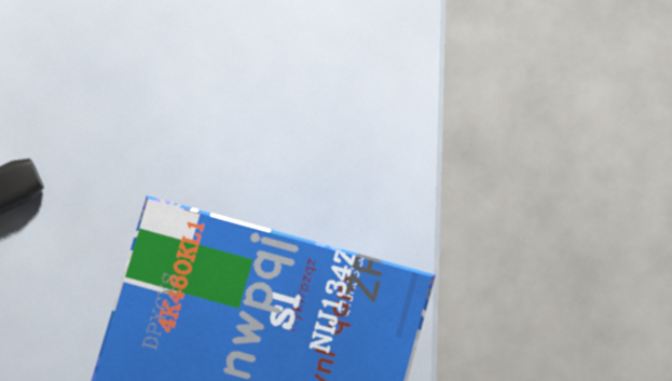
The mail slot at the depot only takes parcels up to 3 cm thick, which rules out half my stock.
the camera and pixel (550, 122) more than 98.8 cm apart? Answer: yes
